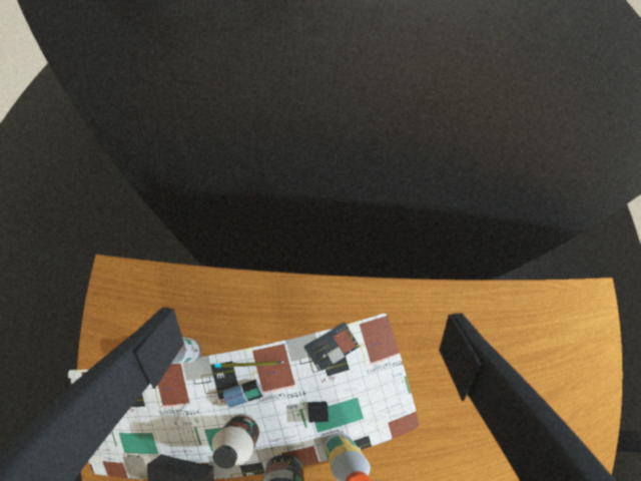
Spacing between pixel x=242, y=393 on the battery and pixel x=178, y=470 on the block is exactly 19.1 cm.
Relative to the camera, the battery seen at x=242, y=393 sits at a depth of 38.8 cm.
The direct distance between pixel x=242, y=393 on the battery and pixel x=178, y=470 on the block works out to 19.1 cm.
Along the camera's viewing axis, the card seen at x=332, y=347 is 46.2 cm out.
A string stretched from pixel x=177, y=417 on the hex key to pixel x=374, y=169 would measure 61.9 cm.
